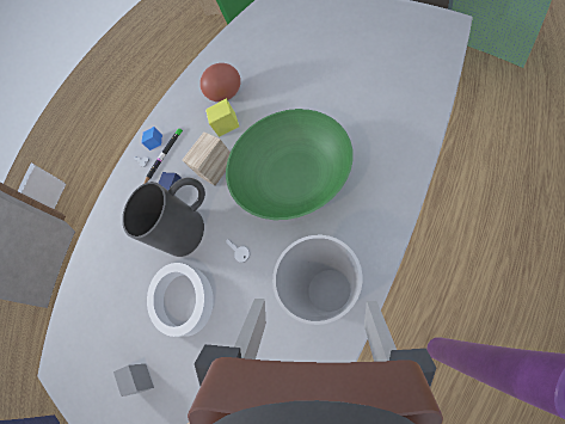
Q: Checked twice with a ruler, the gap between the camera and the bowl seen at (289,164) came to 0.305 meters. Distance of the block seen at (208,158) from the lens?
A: The camera is 0.296 meters from the block seen at (208,158).
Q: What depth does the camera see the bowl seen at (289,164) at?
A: 0.305 meters from the camera.
